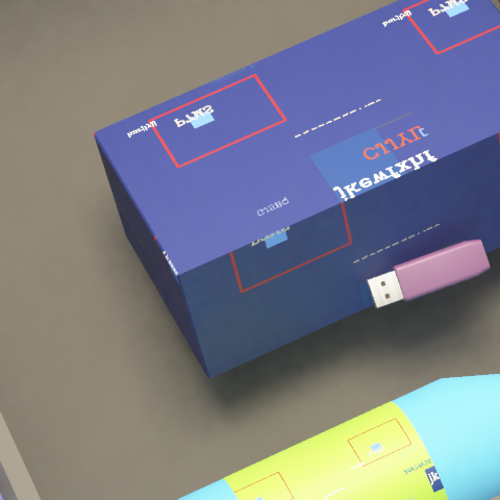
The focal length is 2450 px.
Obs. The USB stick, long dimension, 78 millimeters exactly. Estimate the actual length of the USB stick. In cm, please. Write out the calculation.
True size = 7.8 cm (your figure)
Answer: 7.8 cm
